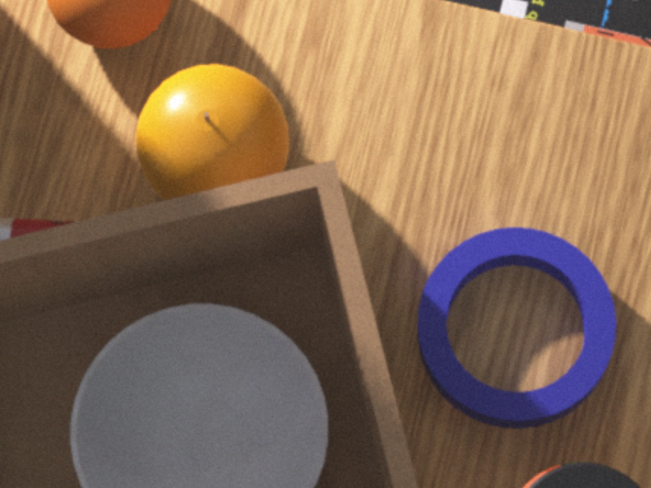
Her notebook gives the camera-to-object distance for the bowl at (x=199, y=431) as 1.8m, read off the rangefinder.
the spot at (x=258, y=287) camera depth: 1.8m
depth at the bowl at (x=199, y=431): 1.8m
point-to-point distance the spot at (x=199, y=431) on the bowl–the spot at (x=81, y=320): 0.1m
